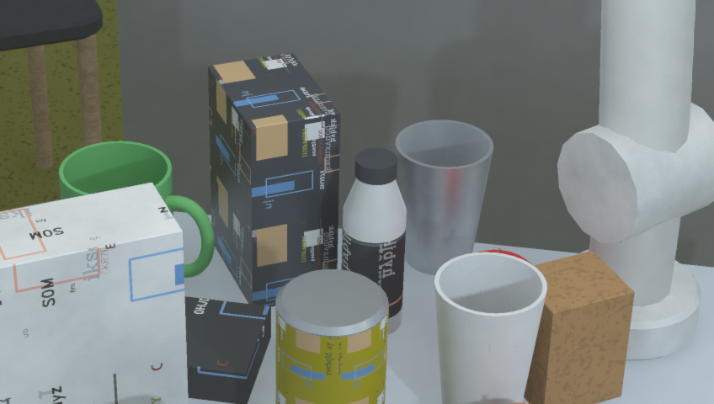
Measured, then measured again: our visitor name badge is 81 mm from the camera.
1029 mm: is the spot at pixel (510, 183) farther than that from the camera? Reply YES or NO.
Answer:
YES
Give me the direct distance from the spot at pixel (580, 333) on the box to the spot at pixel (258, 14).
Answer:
501 mm
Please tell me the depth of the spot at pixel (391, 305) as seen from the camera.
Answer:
1312 mm
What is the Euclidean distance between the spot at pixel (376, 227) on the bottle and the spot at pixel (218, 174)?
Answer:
159 mm
